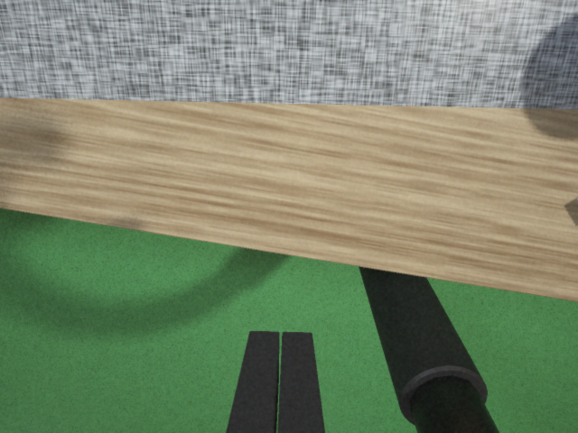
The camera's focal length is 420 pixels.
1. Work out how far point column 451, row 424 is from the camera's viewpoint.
Roughly 36.8cm.
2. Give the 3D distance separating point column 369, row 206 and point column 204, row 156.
My estimate is 14.7cm.
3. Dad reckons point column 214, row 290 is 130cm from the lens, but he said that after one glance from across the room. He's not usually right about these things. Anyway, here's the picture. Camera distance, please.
121.9cm.
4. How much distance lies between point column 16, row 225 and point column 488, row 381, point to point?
Just about 148.3cm.
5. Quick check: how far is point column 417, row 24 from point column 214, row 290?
102.5cm or so.
